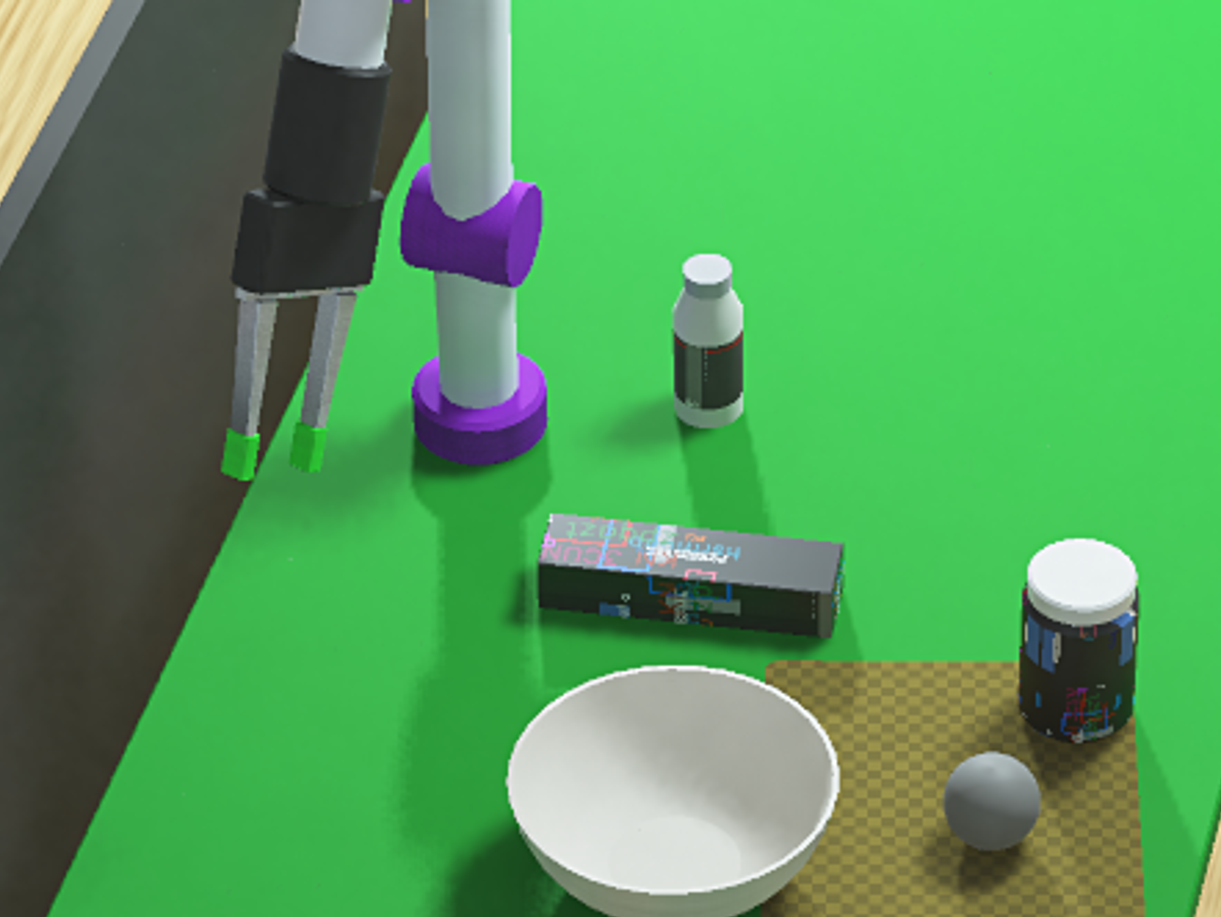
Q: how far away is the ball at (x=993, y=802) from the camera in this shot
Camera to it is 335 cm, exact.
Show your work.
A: Depth: about 335.0 cm (your figure)
There's nothing to calculate: the depth is 335.0 cm.
